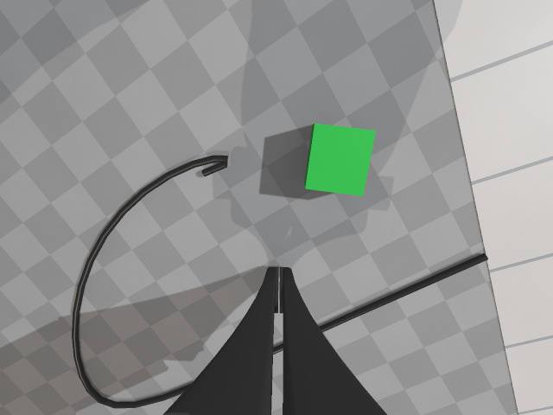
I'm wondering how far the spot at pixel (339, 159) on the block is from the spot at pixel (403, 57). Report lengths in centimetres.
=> 5.6 cm.
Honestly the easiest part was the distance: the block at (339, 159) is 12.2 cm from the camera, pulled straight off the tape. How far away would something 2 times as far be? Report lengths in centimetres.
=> 24.4 cm.
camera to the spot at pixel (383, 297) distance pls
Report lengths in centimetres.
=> 15.7 cm.
